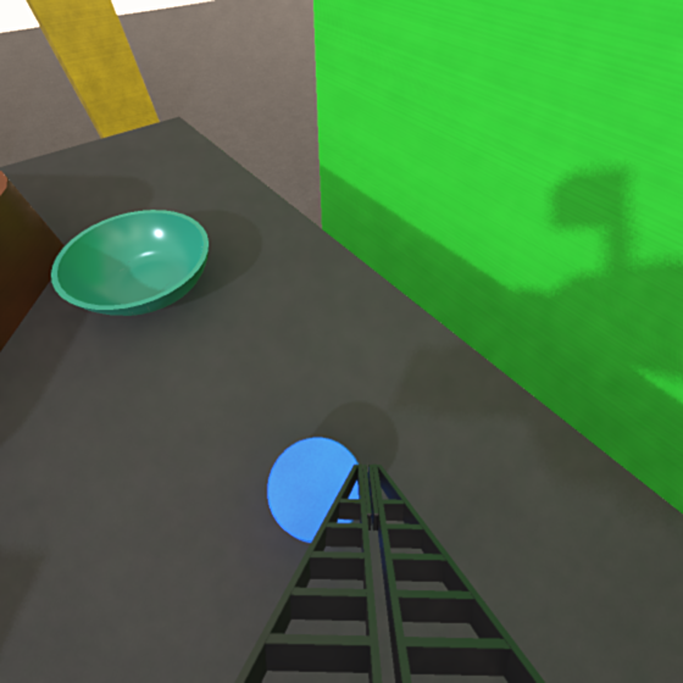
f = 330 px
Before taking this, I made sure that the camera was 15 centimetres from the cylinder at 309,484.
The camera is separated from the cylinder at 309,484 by 15 centimetres.
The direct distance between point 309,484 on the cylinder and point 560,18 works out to 40 centimetres.
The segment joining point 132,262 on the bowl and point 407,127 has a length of 38 centimetres.
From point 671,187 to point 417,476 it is 32 centimetres.
